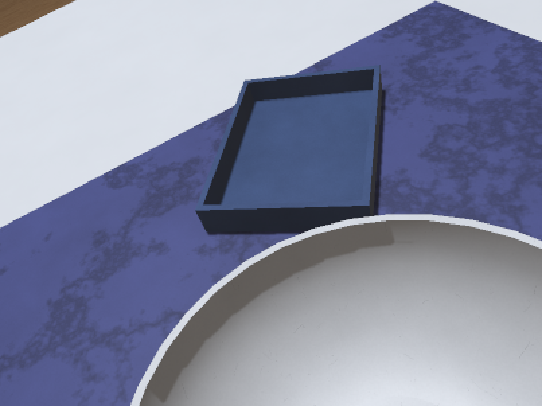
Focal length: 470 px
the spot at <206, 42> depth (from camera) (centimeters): 43
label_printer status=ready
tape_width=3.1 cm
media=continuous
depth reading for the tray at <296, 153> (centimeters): 28.8
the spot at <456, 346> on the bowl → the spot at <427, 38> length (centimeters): 24.7
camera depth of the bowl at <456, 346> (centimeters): 17.3
